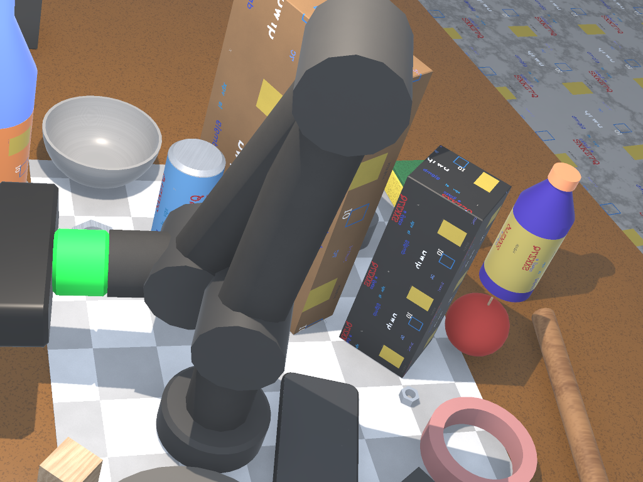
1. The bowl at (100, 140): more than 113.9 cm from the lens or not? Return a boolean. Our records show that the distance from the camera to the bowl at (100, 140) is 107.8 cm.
False.
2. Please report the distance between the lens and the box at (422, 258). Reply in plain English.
It's 87.5 cm away.
